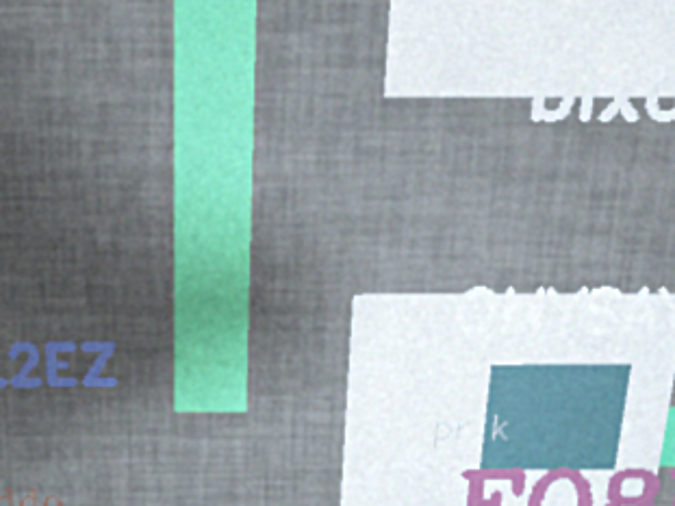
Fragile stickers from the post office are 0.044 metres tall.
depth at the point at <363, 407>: 0.166 metres.
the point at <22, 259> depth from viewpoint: 0.148 metres.
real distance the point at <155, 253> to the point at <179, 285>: 0.007 metres.
